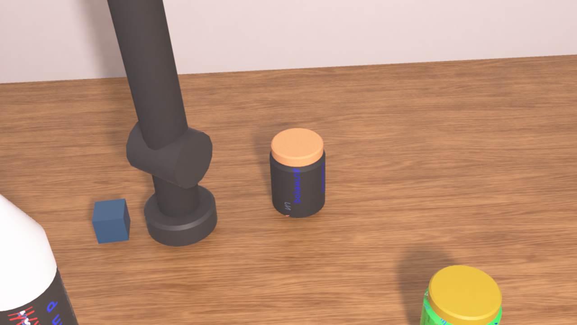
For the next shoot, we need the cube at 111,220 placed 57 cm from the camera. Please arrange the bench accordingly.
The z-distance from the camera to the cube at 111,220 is 79 cm.
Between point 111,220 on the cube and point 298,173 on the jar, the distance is 24 cm.
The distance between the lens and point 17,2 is 105 cm.
